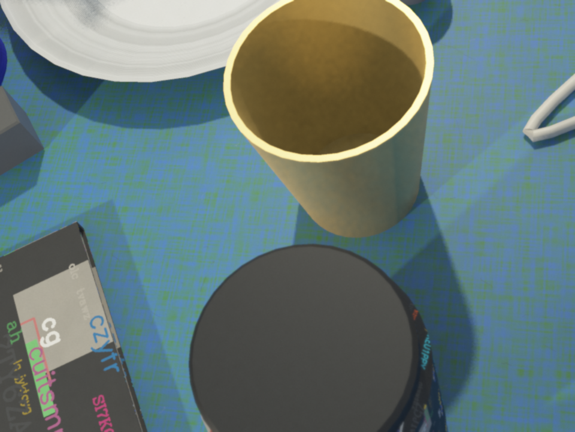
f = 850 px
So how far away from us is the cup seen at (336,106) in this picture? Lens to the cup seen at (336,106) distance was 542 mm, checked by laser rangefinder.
542 mm
